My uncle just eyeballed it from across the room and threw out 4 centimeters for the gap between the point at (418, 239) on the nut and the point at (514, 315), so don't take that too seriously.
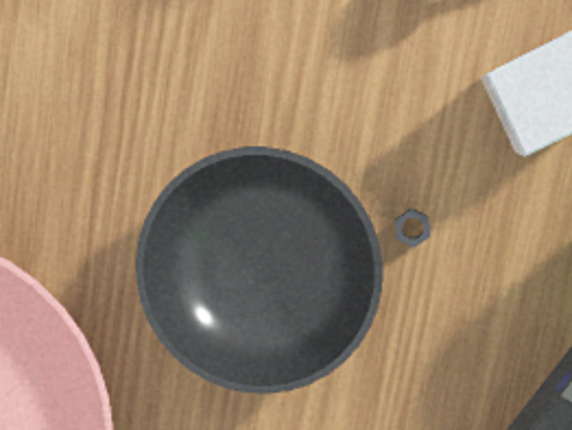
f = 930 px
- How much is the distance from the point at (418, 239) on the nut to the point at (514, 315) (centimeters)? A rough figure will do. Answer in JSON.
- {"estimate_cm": 5}
